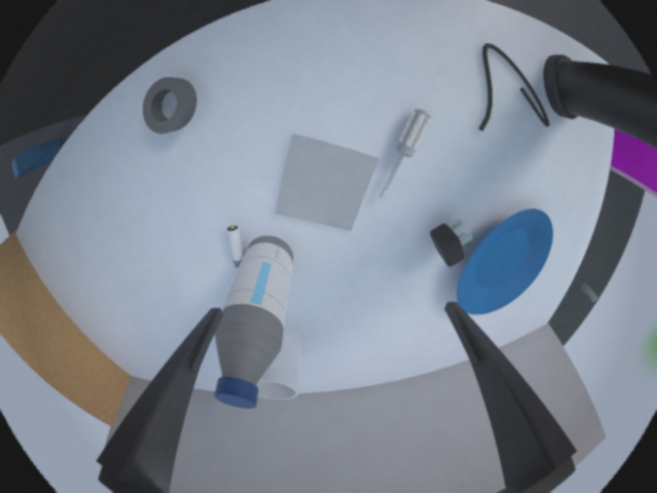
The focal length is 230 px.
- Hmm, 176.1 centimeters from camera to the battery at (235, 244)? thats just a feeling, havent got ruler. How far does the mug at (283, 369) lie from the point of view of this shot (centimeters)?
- approximately 27 centimeters
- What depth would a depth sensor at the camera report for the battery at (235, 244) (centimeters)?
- approximately 23.5 centimeters
